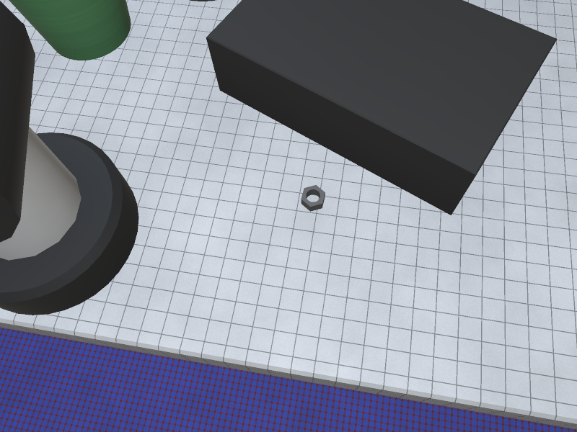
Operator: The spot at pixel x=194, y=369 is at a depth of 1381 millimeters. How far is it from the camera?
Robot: According to the information above, 1381 millimeters.
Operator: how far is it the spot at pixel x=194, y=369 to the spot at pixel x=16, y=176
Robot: I get 1251 millimeters.
